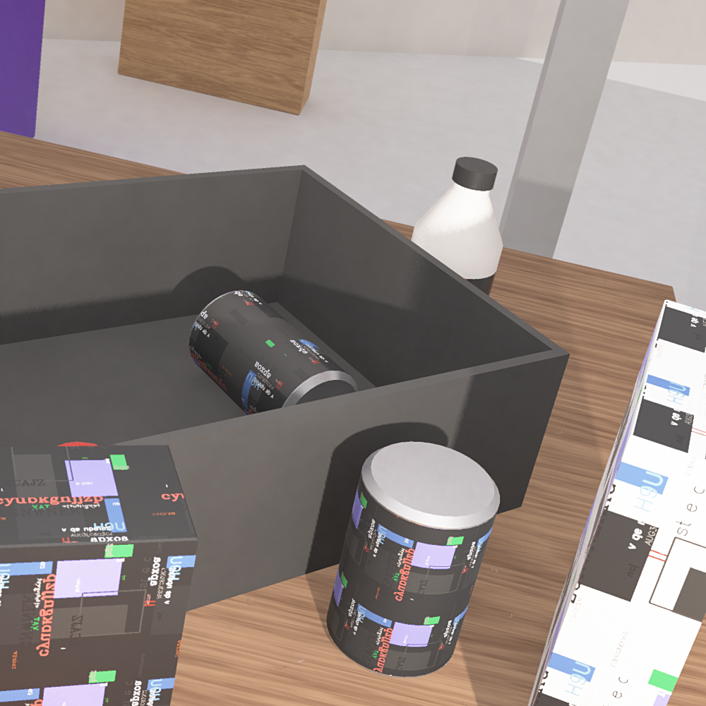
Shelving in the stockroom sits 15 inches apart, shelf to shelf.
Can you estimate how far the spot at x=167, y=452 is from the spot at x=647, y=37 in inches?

204 inches

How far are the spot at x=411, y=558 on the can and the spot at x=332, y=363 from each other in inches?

9 inches

